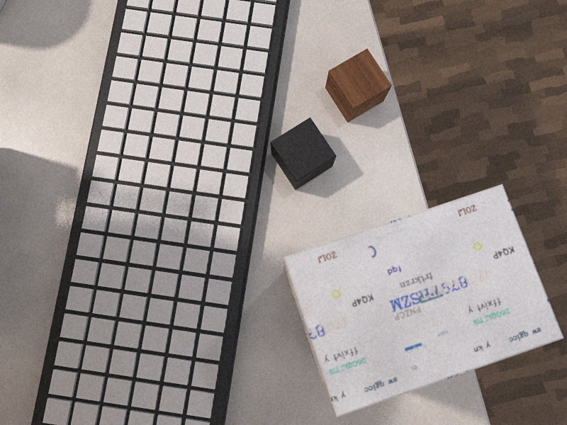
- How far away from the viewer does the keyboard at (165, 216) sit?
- Approx. 377mm
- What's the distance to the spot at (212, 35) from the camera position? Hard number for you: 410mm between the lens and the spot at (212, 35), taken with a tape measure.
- 410mm
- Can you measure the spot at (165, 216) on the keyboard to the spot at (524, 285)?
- Approx. 260mm
